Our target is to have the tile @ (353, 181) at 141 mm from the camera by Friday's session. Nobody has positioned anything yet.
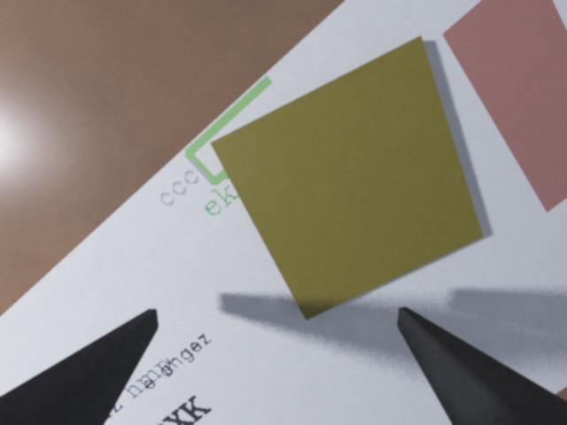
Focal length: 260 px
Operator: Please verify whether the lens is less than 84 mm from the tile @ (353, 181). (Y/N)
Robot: N.
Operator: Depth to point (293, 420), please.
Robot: 150 mm.
